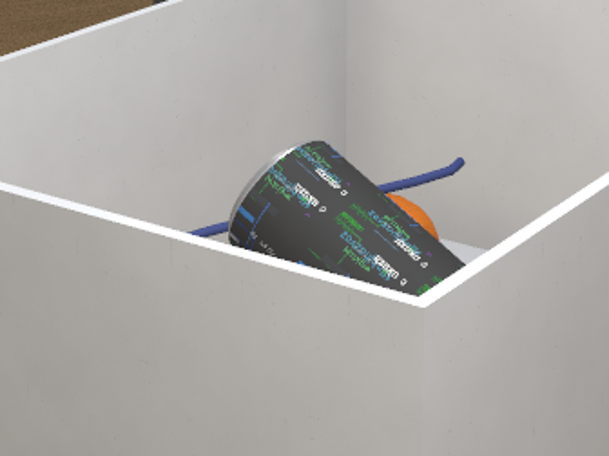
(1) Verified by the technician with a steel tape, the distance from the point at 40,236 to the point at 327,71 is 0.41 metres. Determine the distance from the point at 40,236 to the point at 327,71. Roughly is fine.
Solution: 0.41 metres
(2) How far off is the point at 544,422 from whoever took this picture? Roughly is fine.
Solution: about 0.64 metres
